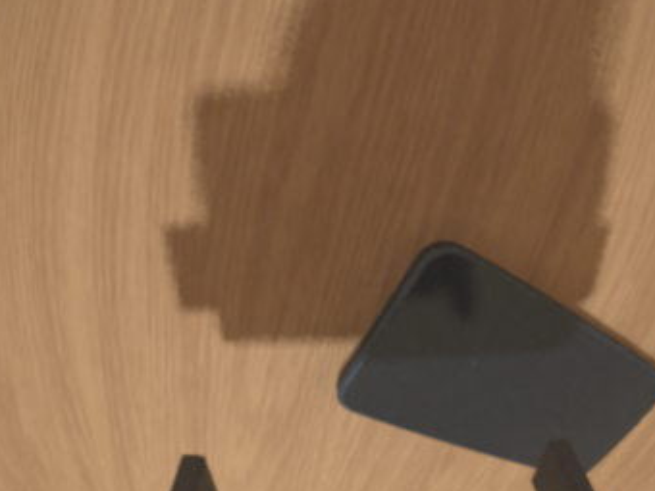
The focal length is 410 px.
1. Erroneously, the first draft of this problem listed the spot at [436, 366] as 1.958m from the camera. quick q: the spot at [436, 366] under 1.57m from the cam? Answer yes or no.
yes
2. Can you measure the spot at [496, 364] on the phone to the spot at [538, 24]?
~0.115m
